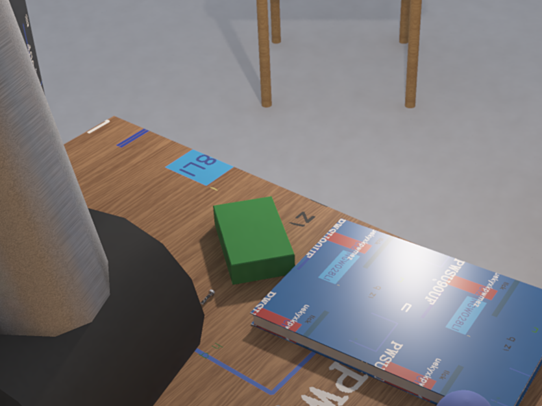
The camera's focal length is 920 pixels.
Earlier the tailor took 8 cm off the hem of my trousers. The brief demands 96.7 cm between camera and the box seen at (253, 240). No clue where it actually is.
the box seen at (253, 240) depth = 79.9 cm
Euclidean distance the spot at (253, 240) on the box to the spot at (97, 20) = 227.9 cm
